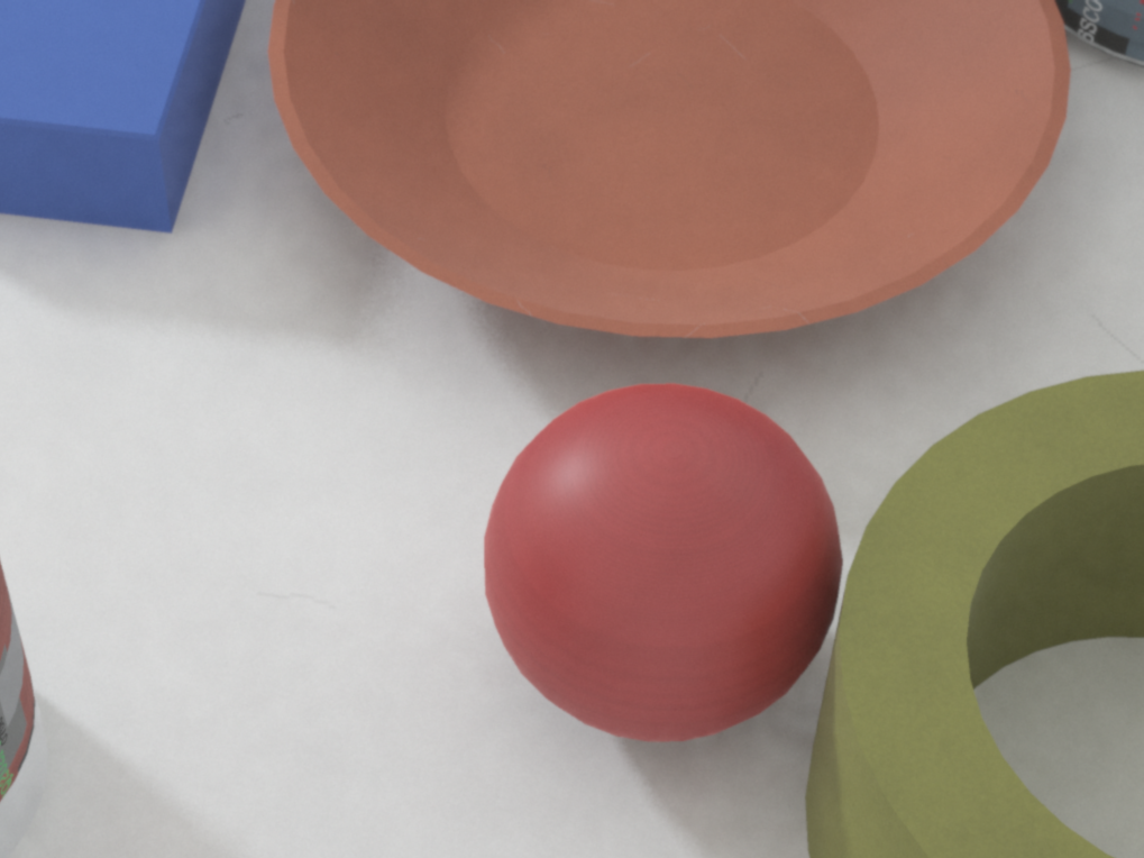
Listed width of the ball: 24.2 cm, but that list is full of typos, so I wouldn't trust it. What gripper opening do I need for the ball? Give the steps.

Depth: about 38.2 cm
Endpoints: (484, 563), (842, 563)
Apparent span = 842 - 484 = 358 px
Focal length: about 2480 px
Real span = depth * apparent span / focal length = 38.2 * 358 / 2480 = 5.5 cm
